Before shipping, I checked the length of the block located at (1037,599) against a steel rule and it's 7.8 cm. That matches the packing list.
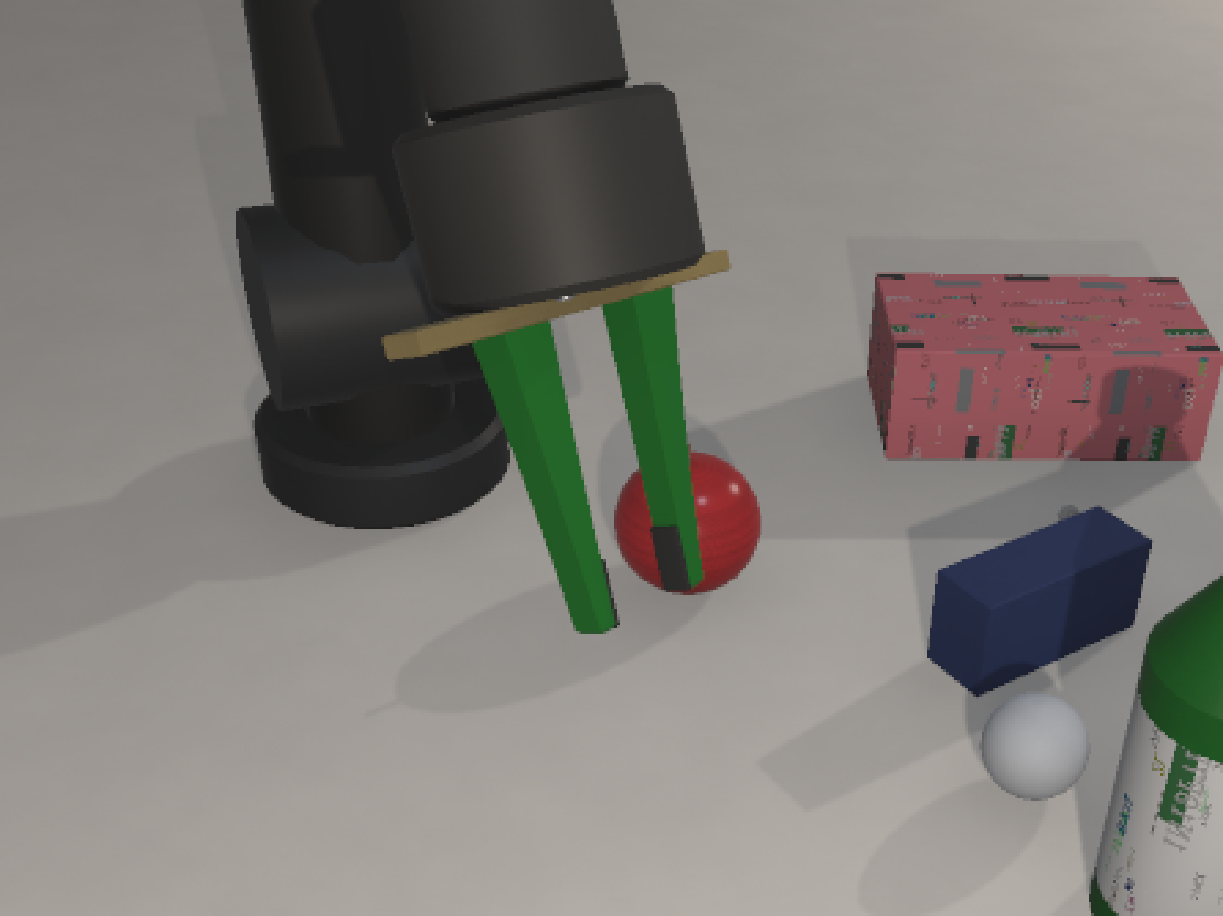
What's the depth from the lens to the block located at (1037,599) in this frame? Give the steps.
True size = 7.8 cm, as given
Edges: (926, 647), (1149, 548)
Size in pixels = √((1149 - 926)² + (647 - 548)²) = 244 px
Focal length ≈ 1620 px
Depth = focal length × true size / size in pixels = 1620 × 7.8 / 244 = 51.8 cm
